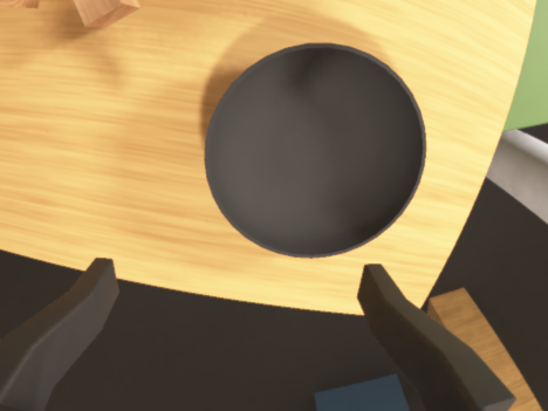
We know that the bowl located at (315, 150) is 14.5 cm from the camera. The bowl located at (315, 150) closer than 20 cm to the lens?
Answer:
Yes
